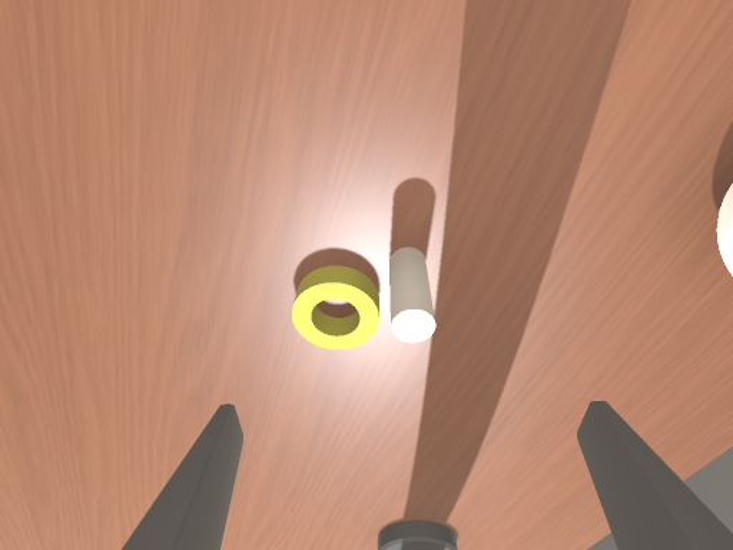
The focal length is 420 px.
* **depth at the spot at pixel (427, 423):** 37 cm
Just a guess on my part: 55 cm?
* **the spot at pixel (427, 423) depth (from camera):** 37 cm
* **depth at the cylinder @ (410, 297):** 22 cm
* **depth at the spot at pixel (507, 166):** 23 cm
